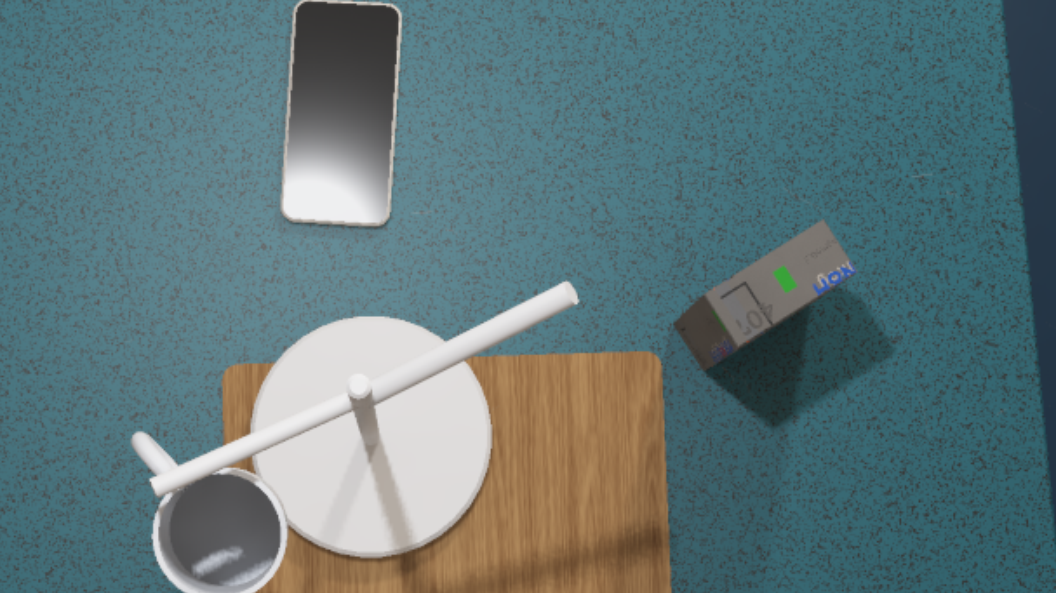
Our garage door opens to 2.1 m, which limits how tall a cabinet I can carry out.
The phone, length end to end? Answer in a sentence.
The overall length of the phone works out to 0.15 m.
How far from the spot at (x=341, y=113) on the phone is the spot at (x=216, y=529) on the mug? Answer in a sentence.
The distance from the spot at (x=216, y=529) on the mug to the spot at (x=341, y=113) on the phone is 0.37 m.
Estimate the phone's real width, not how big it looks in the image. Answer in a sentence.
Measured across, the phone comes to 0.07 m.
